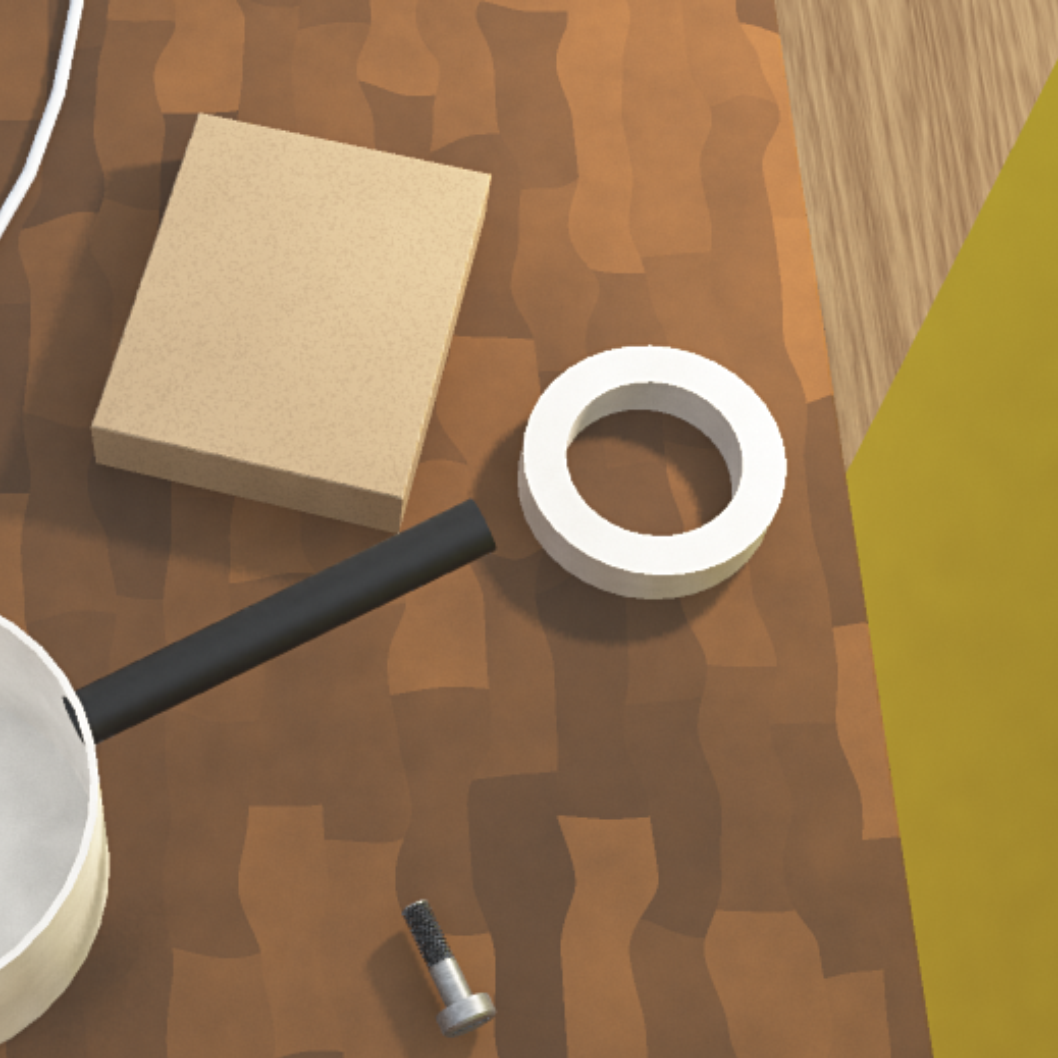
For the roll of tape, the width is 0.11 m.
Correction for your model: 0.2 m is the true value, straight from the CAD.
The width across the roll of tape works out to 0.2 m.
